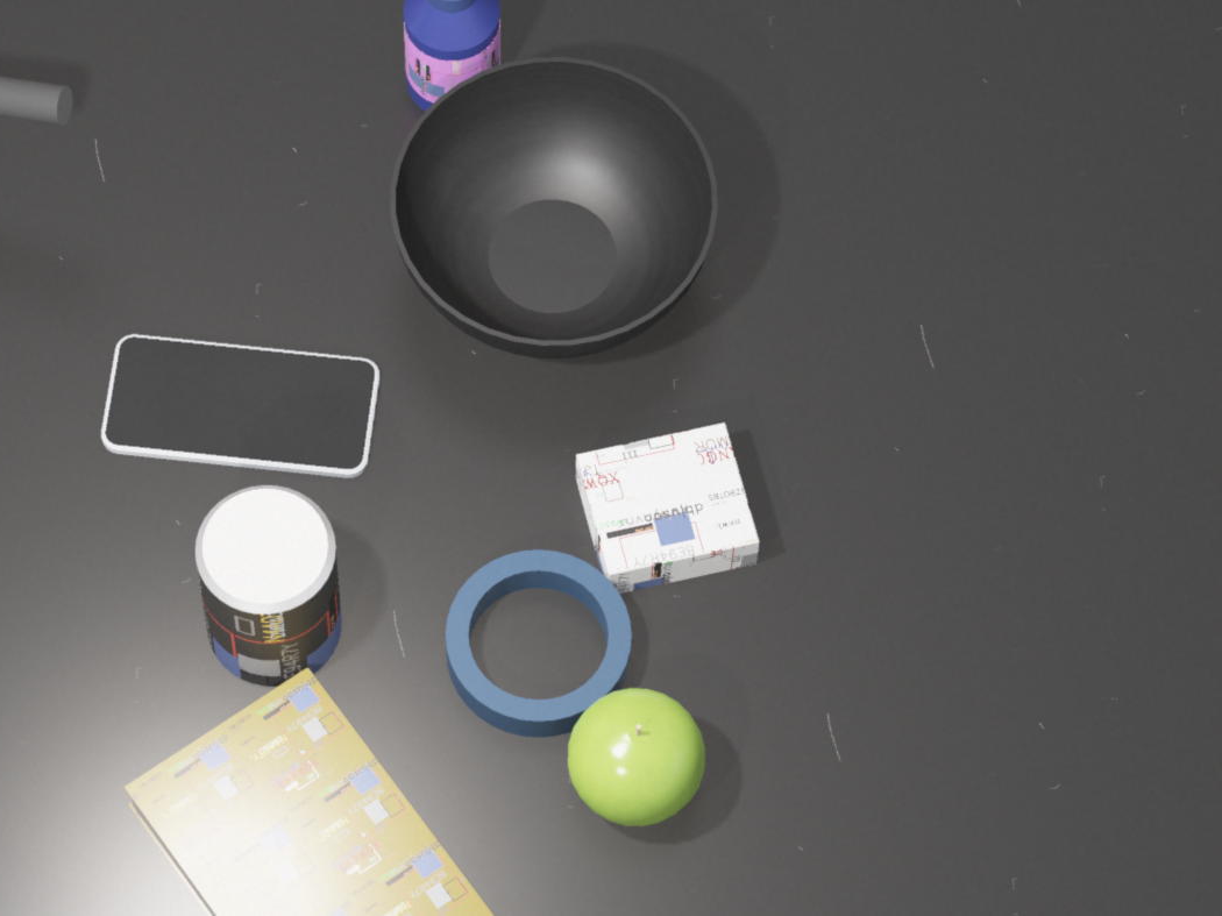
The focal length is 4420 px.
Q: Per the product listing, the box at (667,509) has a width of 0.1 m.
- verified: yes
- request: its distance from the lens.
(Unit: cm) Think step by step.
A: True size = 10.0 cm, as given
Endpoints: (589, 526), (743, 492)
Size in the image = sqrt((743 - 589)**2 + (526 - 492)**2) = 158 px
Depth = focal length * true size / size in the image = 4420 * 10.0 / 158 = 279.7 cm
